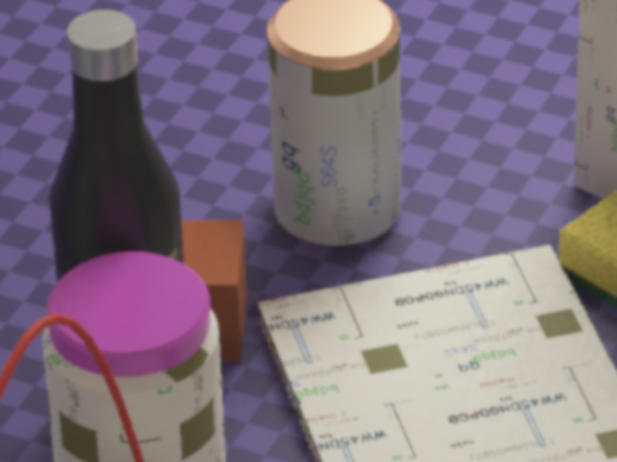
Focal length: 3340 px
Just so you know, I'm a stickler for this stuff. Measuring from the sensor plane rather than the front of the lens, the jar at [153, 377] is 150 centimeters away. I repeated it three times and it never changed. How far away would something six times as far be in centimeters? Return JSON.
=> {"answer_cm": 900}
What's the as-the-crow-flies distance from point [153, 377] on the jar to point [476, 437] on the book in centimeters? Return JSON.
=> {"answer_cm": 20}
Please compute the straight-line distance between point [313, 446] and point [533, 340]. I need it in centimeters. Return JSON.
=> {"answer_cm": 13}
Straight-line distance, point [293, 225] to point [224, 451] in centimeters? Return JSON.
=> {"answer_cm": 21}
